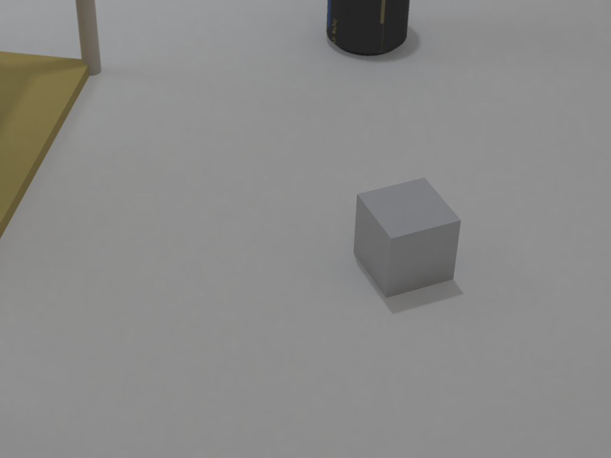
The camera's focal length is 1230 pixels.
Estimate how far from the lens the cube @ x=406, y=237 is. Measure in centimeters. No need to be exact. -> It's about 74 centimeters away.
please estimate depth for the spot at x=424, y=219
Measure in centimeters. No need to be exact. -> 75 centimeters from the camera.
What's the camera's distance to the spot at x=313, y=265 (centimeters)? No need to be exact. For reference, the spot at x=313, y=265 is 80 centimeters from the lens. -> The stated value is 80 centimeters.
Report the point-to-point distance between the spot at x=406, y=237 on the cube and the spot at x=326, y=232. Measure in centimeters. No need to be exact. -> 9 centimeters
